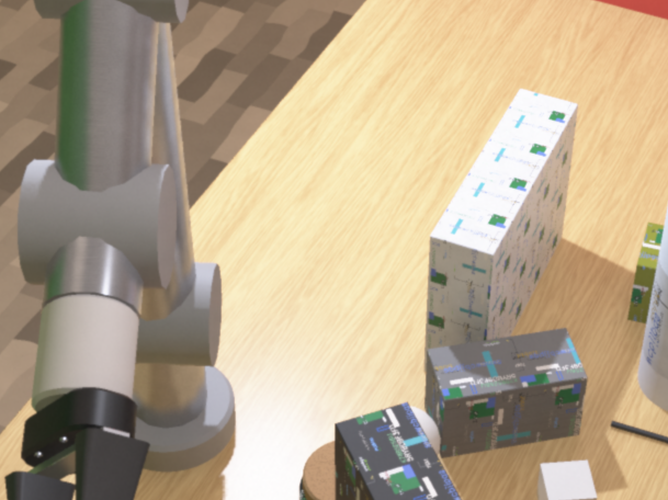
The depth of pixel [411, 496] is 1021 millimeters.
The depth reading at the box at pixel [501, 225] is 1402 millimeters.
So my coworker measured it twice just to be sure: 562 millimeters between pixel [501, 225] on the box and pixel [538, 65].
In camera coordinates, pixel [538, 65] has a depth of 2050 millimeters.
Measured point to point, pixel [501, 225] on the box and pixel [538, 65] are 562 millimeters apart.
